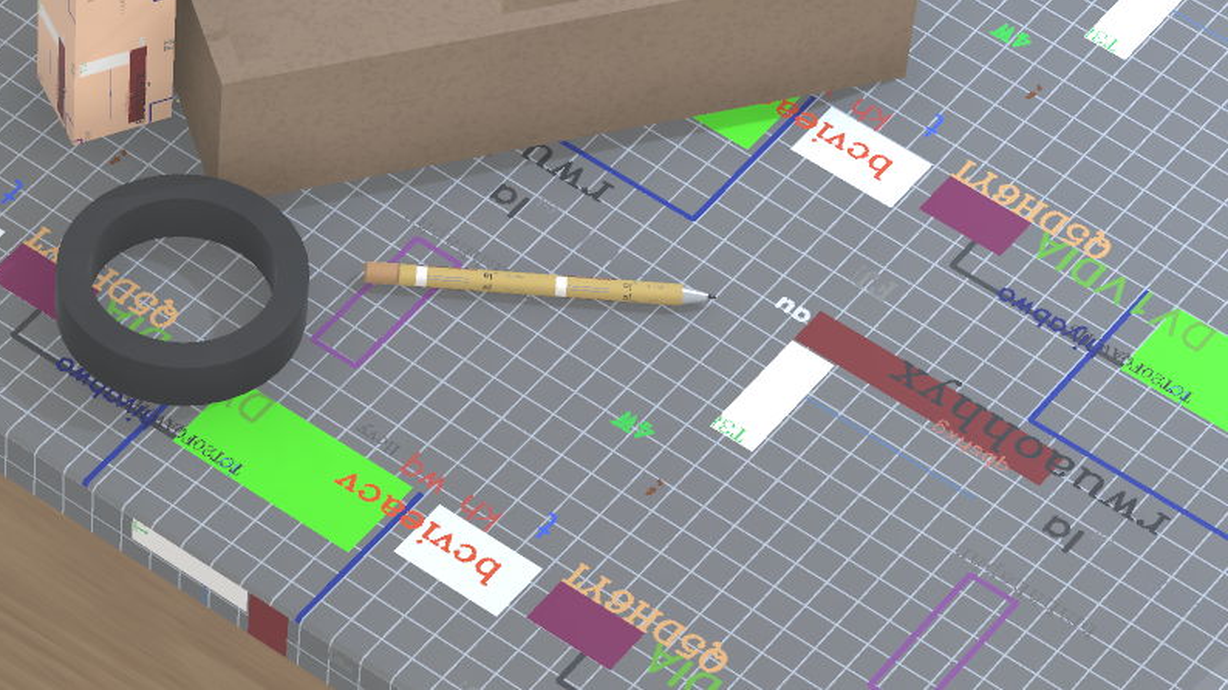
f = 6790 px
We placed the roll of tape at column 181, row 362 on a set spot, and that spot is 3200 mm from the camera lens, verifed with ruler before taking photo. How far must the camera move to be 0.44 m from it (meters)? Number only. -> 2.76
